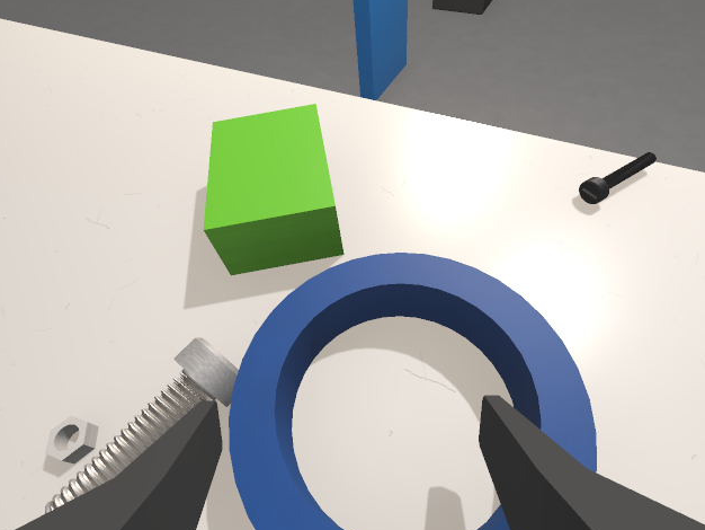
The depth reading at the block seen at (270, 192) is 15.9 centimeters.
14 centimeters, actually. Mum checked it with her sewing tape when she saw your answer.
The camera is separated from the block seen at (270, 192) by 14 centimeters.
